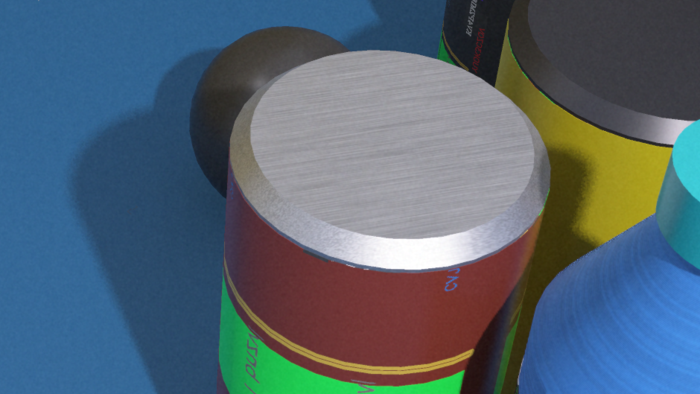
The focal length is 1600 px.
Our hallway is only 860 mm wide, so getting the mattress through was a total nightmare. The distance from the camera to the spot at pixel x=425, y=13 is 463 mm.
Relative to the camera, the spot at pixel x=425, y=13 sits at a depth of 463 mm.
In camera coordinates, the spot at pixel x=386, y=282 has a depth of 252 mm.
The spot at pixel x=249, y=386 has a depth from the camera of 285 mm.
